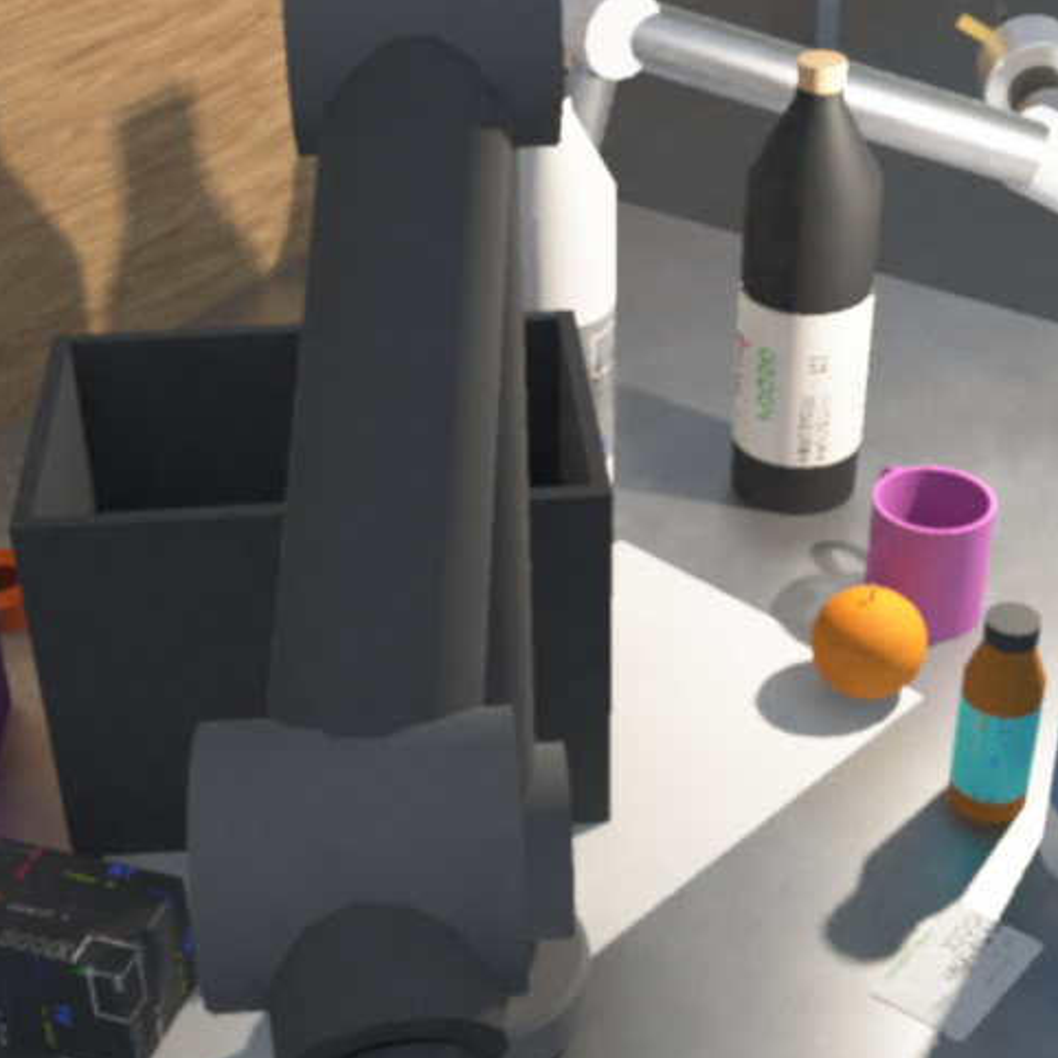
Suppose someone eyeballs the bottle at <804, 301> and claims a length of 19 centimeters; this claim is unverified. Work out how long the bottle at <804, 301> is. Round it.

It comes to about 32 centimeters.

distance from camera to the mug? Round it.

Its depth is about 125 centimeters.

